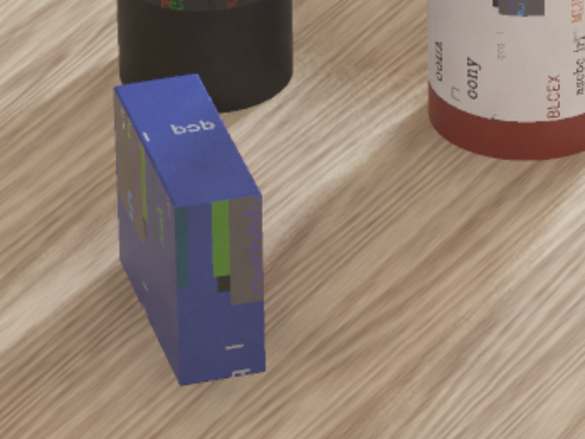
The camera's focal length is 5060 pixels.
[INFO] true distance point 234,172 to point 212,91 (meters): 0.16
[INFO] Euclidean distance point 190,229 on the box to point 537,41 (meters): 0.17
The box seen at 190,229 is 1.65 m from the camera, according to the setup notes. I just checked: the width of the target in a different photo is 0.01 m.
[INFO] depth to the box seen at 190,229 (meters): 1.65
